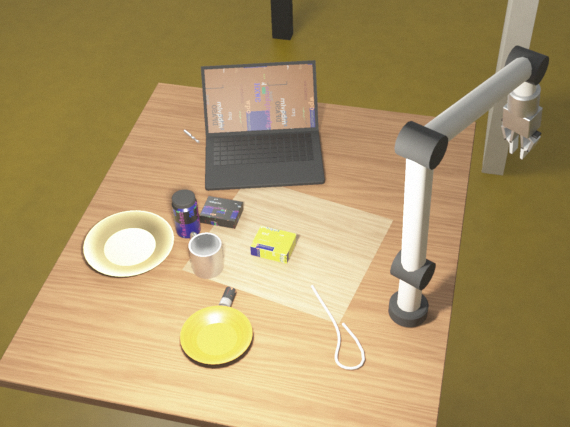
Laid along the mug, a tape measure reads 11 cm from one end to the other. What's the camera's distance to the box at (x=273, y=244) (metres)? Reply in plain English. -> The camera is 2.08 meters from the box at (x=273, y=244).
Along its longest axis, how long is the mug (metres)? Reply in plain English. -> 0.11 meters.
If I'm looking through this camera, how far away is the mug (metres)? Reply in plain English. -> The depth is 2.08 meters.
